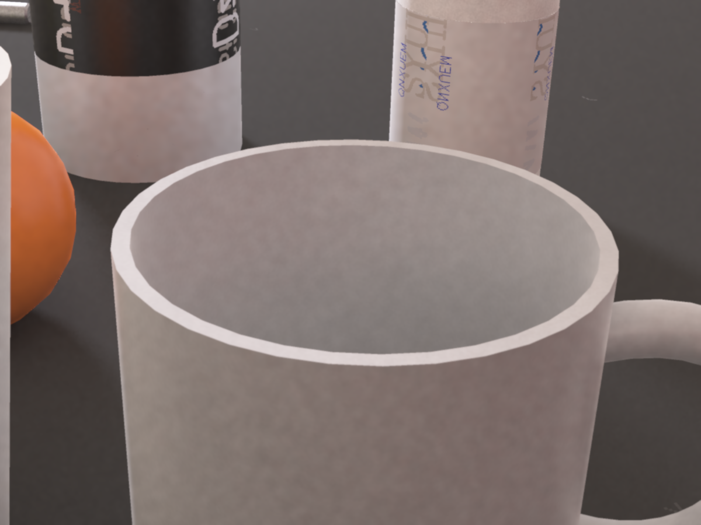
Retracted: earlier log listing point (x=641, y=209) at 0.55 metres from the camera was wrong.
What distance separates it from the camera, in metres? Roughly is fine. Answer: 0.4 metres
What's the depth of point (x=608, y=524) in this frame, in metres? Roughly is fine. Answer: 0.21 metres
